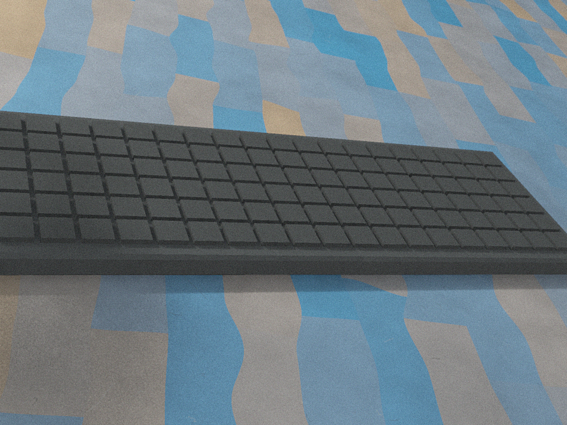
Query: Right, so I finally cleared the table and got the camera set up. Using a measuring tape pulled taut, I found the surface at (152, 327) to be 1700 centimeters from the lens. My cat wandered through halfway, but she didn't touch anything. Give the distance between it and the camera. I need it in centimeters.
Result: Roughly 36 centimeters. The 1700 centimeters figure must have the wrong number or unit.
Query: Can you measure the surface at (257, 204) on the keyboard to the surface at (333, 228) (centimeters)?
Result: Around 5 centimeters
